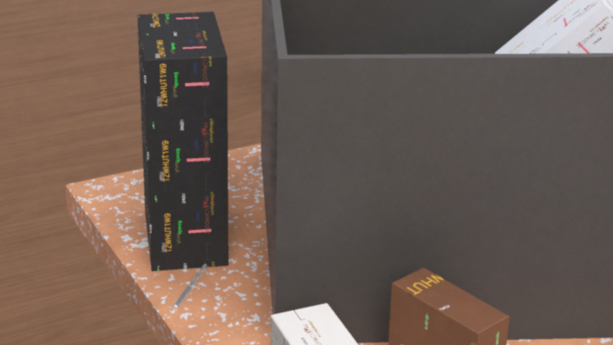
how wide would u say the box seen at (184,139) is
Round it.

I'd estimate 0.06 meters.

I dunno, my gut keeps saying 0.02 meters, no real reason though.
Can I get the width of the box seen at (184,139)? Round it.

Roughly 0.06 meters.

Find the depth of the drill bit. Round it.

About 0.94 meters from the camera.

